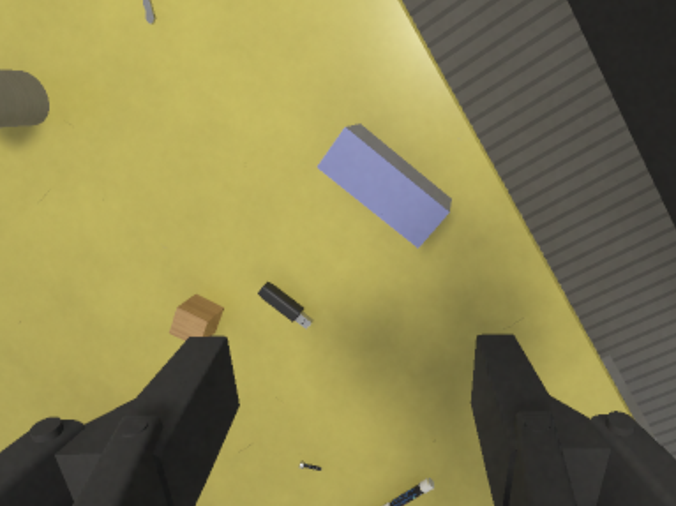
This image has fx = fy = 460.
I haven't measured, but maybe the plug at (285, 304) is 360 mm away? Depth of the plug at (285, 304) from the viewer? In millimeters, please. 379 mm
